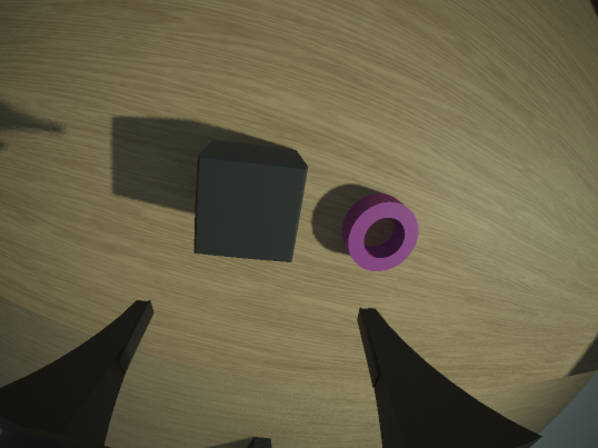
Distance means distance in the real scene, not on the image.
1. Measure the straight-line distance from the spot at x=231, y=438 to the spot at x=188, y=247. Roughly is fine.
About 1.73m.
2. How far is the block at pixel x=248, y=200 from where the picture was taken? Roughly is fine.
Estimated at 0.15m.
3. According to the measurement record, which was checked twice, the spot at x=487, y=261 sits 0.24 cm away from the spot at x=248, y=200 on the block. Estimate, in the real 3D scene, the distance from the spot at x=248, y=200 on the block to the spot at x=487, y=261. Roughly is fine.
That 0.24 cm doesn't fit this picture. I'd estimate 0.24m.
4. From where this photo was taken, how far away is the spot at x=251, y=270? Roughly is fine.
0.23m or so.
